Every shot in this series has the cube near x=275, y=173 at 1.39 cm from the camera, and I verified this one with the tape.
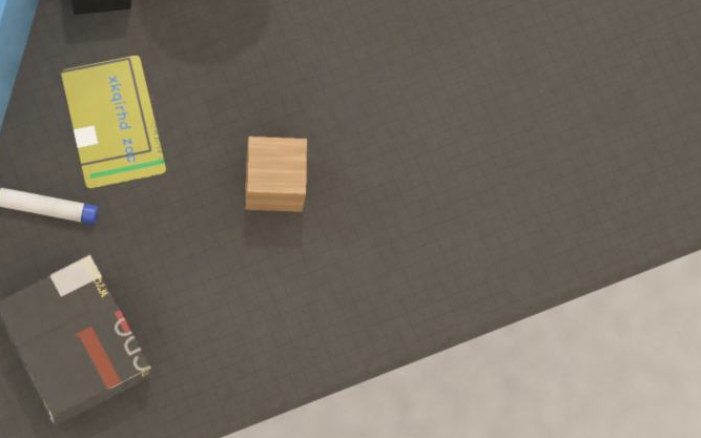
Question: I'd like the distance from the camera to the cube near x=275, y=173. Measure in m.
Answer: About 1.39m, going by the photo. Is 1.39 cm a typo?

